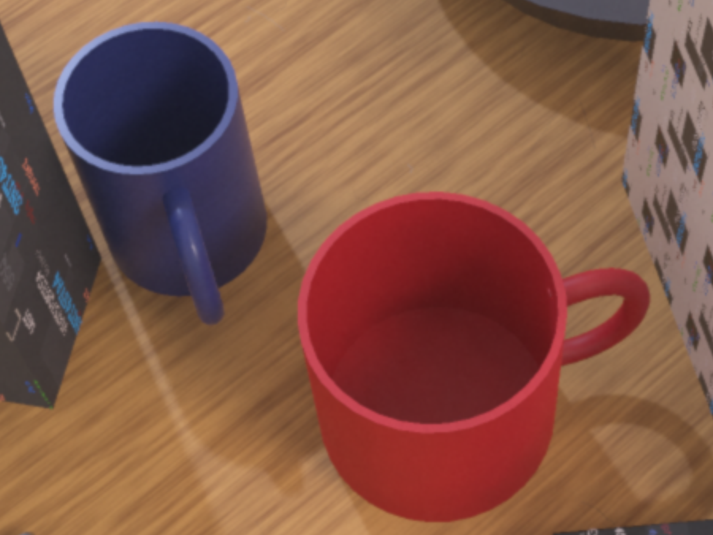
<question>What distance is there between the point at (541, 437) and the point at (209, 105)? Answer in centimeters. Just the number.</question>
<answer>18.7</answer>
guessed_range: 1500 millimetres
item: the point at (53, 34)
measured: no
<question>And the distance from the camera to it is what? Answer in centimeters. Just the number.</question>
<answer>71.8</answer>
